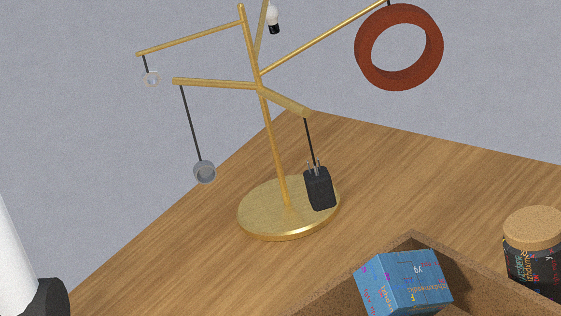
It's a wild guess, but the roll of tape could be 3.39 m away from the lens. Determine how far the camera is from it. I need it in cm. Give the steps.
True size ~ 10.6 cm
Opposite edges: (360, 68), (437, 25)
Size in the image = sqrt((437 - 360)**2 + (68 - 25)**2) = 88 px
Focal length ~ 1780 px
Depth = focal length * true size / size in the image = 1780 * 10.6 / 88 = 214.4 cm
